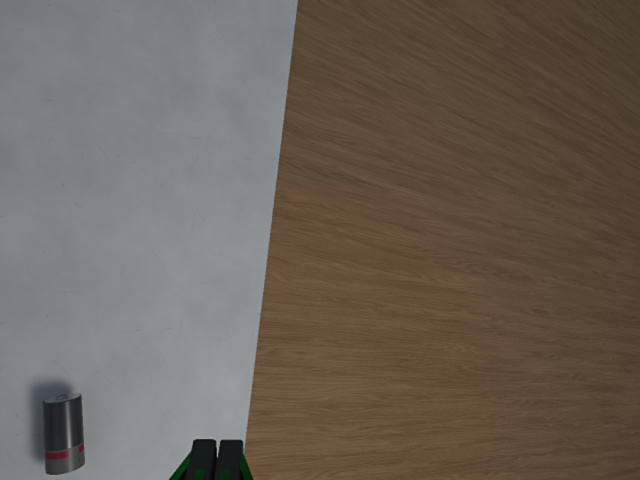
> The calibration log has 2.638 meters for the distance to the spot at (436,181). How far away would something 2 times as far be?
5.276 meters.
